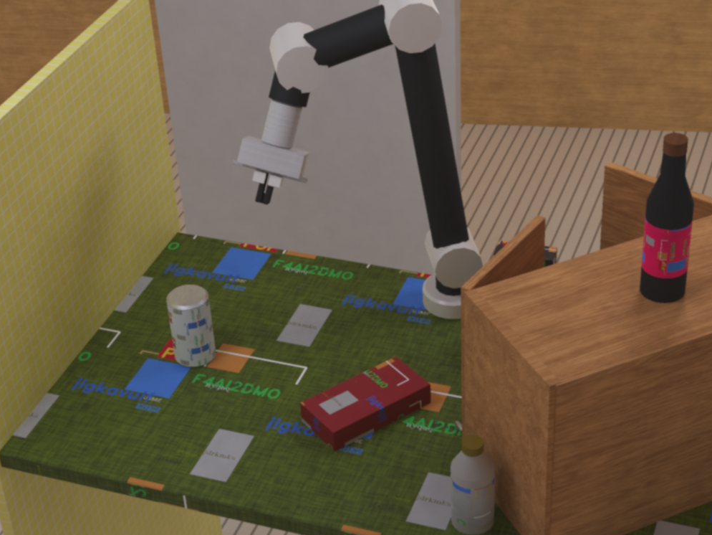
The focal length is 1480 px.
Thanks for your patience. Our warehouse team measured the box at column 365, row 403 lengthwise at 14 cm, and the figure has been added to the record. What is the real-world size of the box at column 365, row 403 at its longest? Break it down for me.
Physical span = 14.0 cm (given)
There's nothing to calculate: the length is 14.0 cm.
